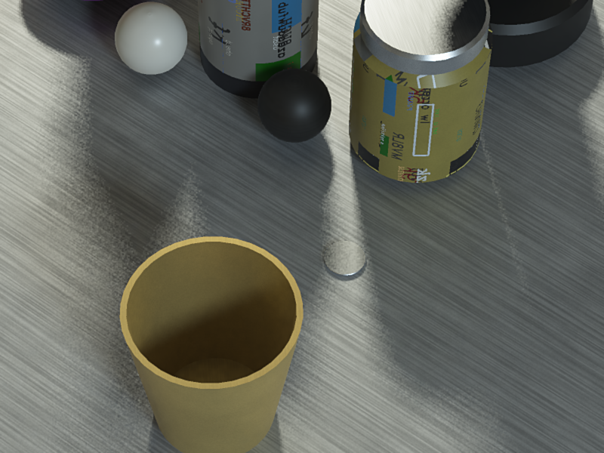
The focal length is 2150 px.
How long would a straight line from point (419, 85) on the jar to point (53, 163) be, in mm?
210 mm
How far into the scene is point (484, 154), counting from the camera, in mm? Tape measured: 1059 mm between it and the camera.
1059 mm
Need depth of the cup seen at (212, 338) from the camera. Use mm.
973 mm
